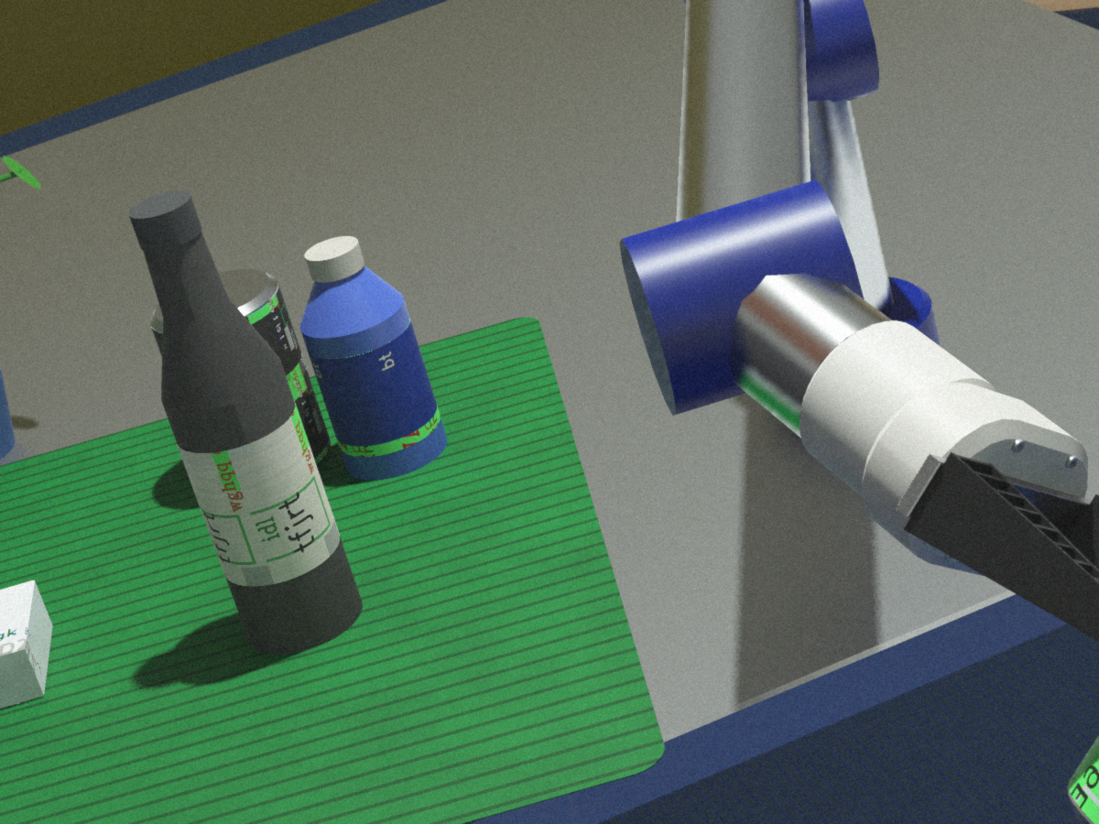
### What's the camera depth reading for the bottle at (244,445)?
116.4 cm

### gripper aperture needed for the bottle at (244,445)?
5.9 cm

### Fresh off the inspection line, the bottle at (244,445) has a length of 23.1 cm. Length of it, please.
23.1 cm

